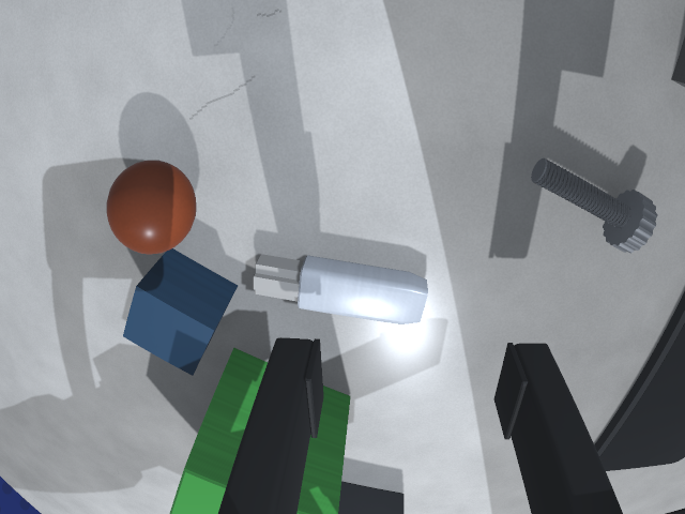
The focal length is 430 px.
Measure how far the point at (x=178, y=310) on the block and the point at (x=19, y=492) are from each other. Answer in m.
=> 0.422
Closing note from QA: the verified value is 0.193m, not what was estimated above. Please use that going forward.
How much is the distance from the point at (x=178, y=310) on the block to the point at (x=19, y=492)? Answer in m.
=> 0.193
